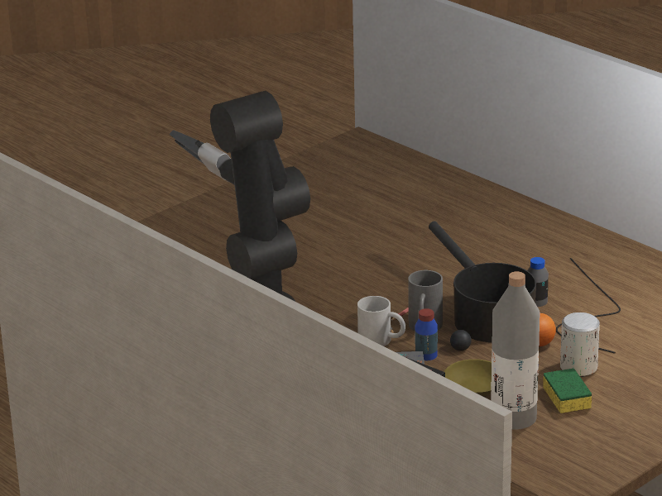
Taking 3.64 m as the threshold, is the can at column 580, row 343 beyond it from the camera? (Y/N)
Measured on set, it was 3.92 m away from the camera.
Y.

